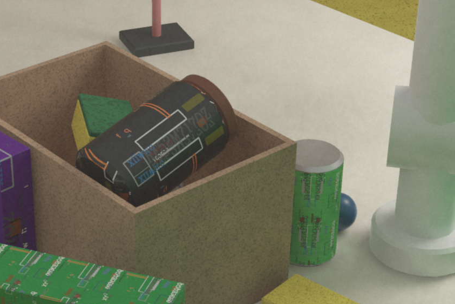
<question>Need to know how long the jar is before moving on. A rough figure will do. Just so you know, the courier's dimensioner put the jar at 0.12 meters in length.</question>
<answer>0.12 meters</answer>
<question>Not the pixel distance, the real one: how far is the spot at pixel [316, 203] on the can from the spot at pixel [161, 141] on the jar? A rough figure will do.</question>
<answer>0.17 meters</answer>
